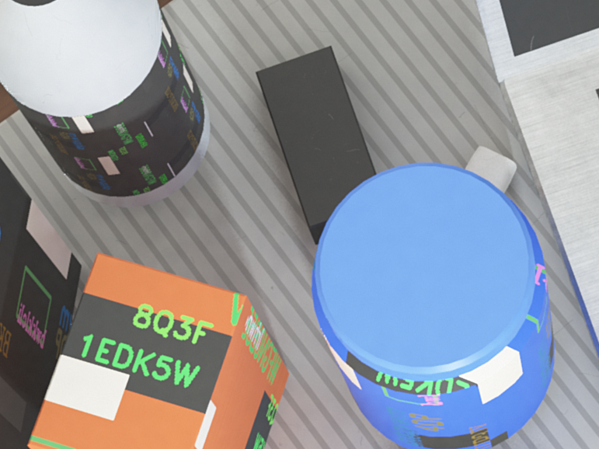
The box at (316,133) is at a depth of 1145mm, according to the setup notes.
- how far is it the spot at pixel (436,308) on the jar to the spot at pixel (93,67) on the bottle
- Approximately 172mm
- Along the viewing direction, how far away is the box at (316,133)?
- 1145mm
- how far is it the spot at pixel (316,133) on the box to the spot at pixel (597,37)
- Approximately 136mm
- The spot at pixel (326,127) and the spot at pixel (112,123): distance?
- Approximately 118mm
